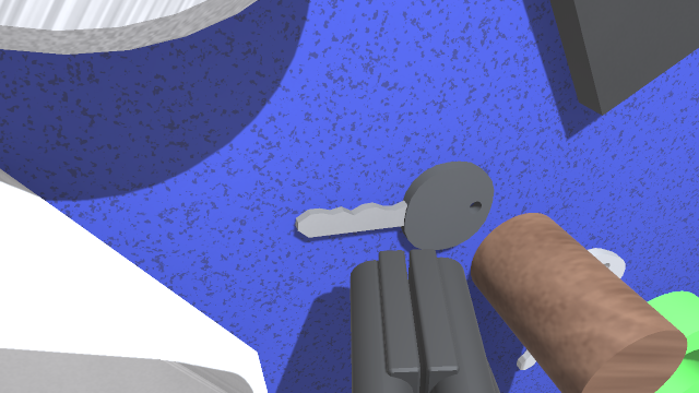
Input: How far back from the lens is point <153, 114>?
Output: About 10.4 cm
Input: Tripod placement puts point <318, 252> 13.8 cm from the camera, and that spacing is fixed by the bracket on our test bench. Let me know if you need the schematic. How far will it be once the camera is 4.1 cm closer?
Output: 9.7 cm
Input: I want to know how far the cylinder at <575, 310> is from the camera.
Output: About 12.8 cm
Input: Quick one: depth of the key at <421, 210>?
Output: About 13.8 cm
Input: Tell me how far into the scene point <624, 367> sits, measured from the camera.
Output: About 12.2 cm
